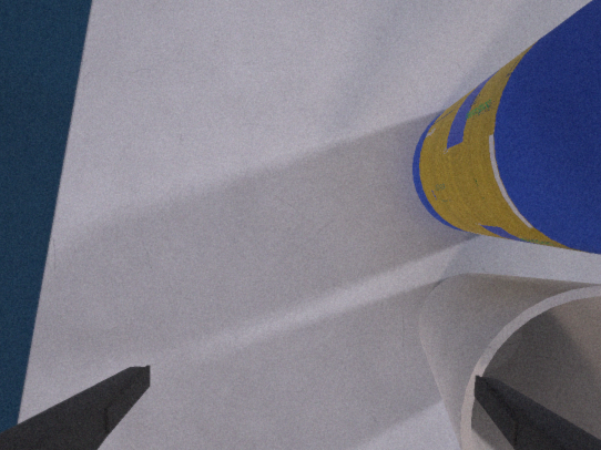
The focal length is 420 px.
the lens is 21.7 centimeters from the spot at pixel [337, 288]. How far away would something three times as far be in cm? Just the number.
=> 65.1
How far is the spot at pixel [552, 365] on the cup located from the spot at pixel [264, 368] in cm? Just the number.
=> 14
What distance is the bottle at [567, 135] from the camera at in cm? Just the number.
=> 8.9
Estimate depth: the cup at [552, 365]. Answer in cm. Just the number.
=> 18.5
